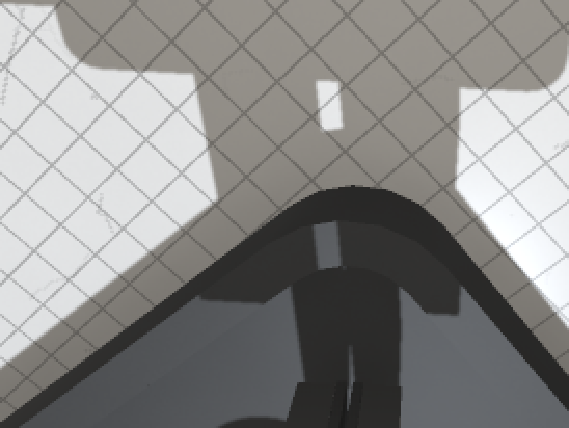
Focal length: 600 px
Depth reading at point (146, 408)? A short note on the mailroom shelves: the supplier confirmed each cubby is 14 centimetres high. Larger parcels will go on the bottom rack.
13.2 centimetres.
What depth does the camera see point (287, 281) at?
9.9 centimetres.
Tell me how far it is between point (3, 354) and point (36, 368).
0.7 centimetres.
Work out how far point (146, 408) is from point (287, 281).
5 centimetres.
